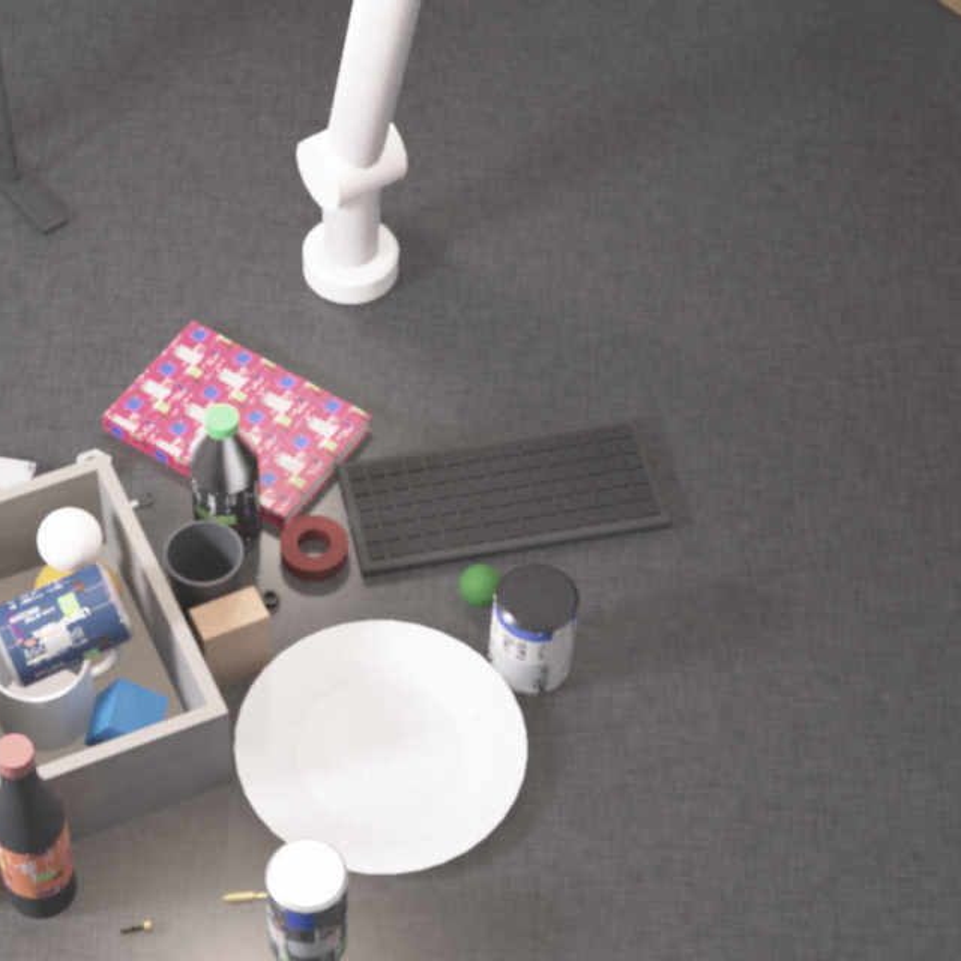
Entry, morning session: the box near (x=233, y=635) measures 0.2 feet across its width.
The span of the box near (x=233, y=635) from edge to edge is 0.2 feet.
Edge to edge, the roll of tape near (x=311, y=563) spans 0.2 feet.
